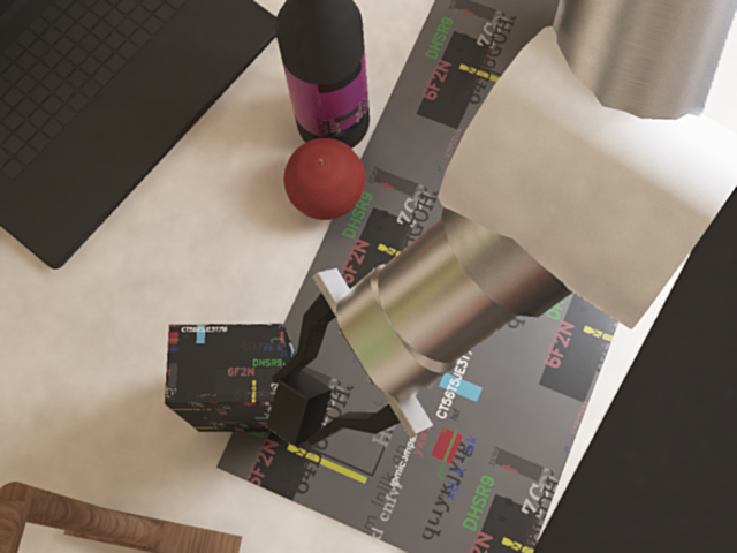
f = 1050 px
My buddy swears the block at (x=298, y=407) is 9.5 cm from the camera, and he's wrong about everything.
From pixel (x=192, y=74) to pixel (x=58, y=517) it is 55.5 cm.
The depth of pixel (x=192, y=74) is 108.8 cm.
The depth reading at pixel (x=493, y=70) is 108.9 cm.
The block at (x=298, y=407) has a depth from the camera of 66.4 cm.
